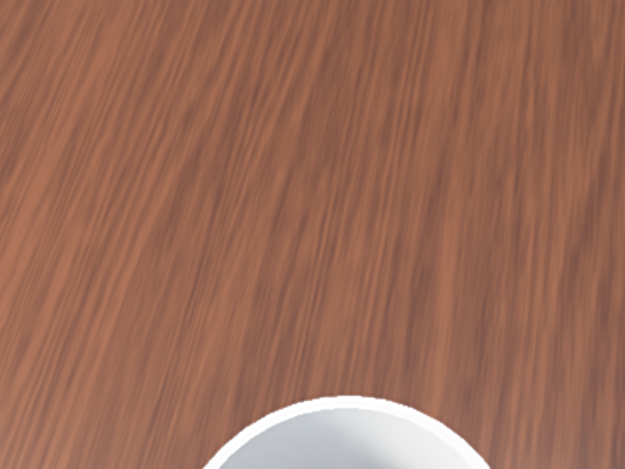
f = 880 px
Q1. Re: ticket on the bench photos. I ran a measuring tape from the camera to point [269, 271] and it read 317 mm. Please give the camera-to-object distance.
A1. 317 mm

